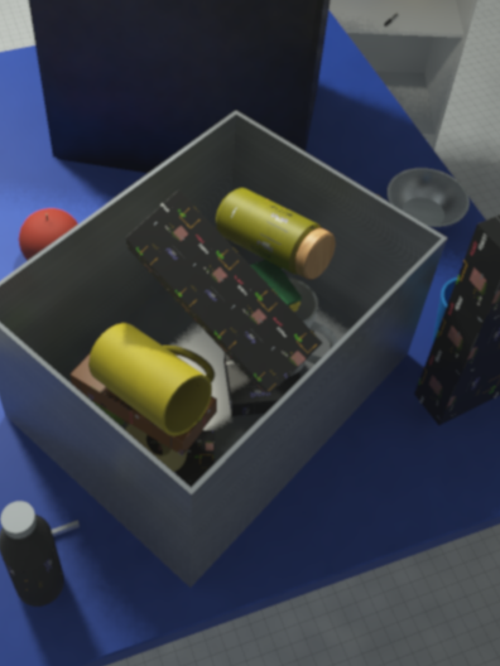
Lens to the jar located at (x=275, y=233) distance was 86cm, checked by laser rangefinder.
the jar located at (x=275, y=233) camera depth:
86cm
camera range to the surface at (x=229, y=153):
98.9cm
